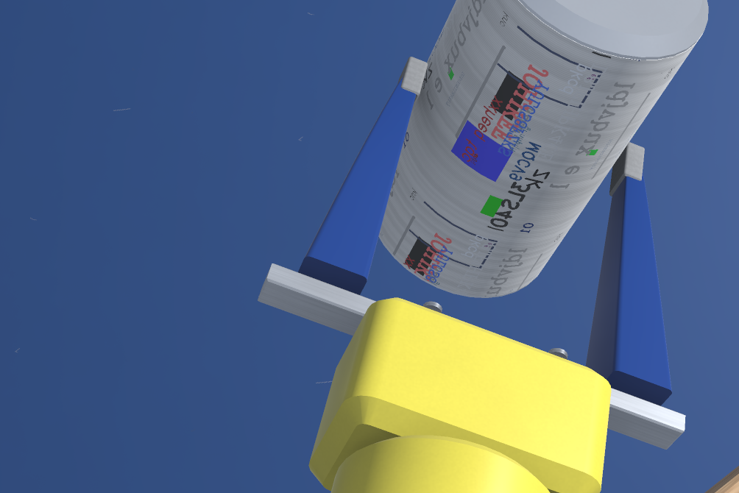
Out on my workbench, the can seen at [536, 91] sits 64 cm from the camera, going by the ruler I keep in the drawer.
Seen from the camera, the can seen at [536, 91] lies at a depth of 64 cm.
